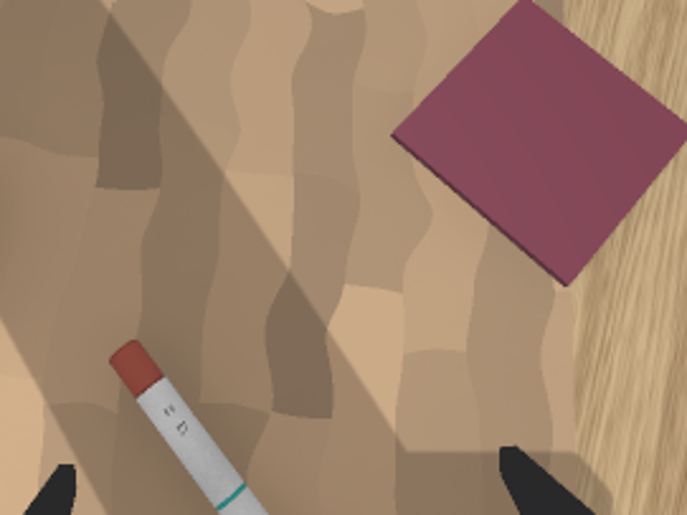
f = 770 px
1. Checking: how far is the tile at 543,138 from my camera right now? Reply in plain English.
The tile at 543,138 has a depth from the camera of 26.9 centimetres.
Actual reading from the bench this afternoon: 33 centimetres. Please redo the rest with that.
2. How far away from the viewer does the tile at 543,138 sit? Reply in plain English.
The range from the camera to the tile at 543,138 is 33 centimetres.
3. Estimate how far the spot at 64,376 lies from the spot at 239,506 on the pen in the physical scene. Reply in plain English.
As the crow flies, the spot at 239,506 on the pen to the spot at 64,376 is 7.9 centimetres.
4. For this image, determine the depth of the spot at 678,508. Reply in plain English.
The spot at 678,508 sits 31.4 centimetres from the camera.
